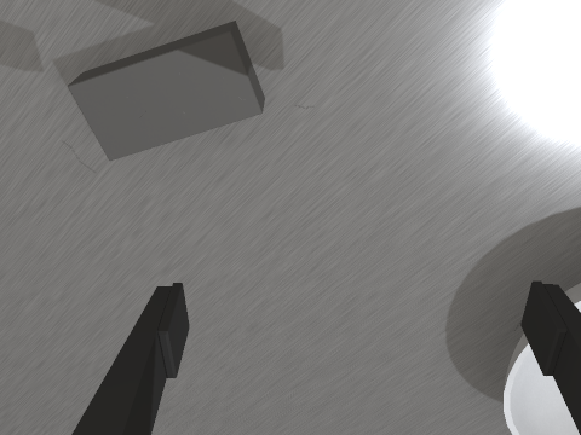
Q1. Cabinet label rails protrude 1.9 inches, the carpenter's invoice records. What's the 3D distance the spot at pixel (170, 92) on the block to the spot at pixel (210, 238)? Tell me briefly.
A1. Somewhere around 2.9 inches.

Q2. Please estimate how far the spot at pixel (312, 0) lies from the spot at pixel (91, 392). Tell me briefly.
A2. I'd say 8.8 inches.

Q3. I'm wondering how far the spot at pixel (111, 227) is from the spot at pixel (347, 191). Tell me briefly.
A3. Around 4 inches.

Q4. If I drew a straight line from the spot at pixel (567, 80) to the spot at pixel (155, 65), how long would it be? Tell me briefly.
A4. Around 5.9 inches, point to point.

